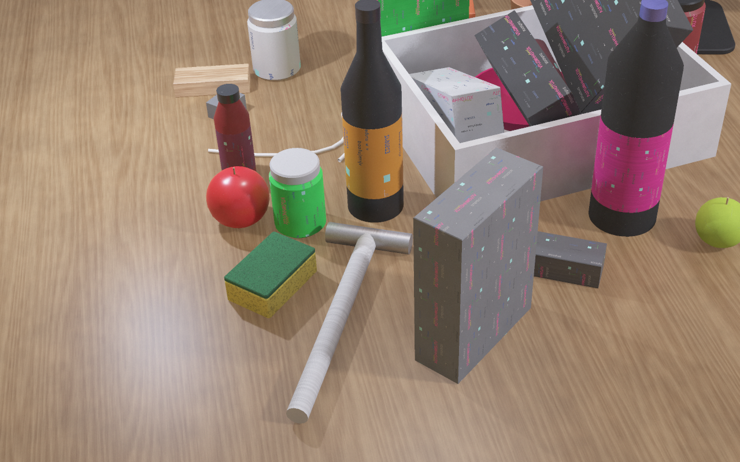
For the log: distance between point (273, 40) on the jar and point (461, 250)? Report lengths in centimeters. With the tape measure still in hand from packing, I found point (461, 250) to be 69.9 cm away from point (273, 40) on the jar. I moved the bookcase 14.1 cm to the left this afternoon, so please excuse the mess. 69.9 cm
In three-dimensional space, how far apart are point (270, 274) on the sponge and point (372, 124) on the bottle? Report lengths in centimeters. 22.3 cm
